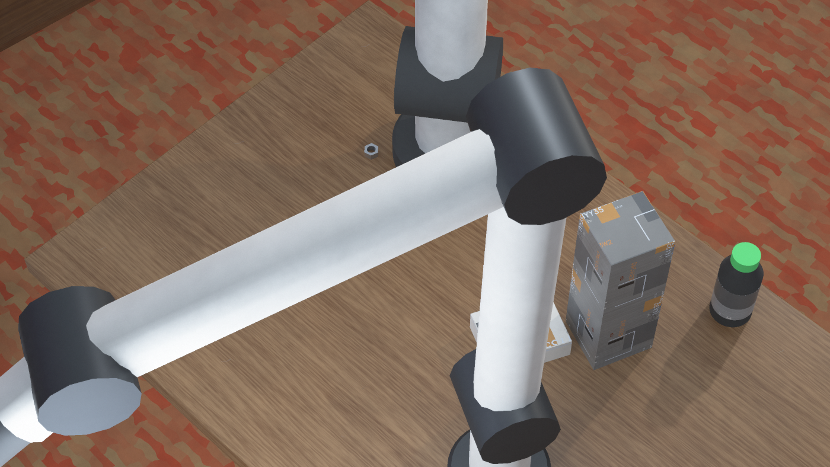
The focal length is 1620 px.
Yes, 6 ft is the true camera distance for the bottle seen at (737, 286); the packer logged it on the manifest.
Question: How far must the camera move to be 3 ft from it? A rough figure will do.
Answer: 3 ft.

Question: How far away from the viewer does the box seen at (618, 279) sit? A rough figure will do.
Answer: 6 ft.

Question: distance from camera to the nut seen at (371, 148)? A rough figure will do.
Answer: 7 ft.

